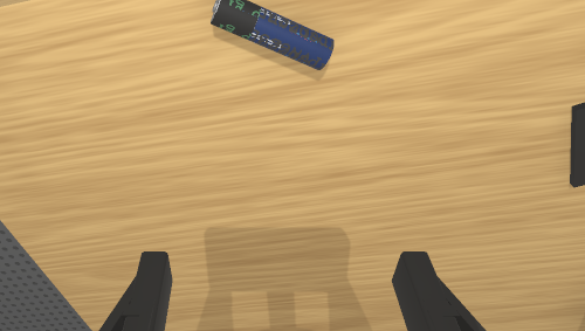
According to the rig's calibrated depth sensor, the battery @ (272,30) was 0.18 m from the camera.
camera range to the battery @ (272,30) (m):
0.18
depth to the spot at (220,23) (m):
0.177
